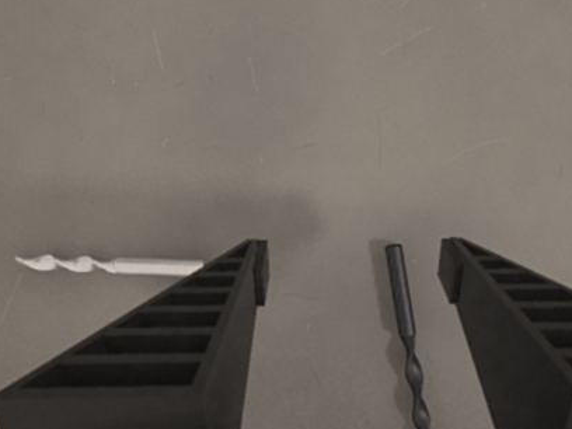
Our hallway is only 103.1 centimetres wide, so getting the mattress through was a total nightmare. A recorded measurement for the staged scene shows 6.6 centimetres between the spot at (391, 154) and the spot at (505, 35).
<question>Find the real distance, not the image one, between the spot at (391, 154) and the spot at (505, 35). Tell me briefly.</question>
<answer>I'll go with the given 6.6 centimetres.</answer>
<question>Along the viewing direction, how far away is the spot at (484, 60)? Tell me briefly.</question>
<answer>It's 18.6 centimetres away.</answer>
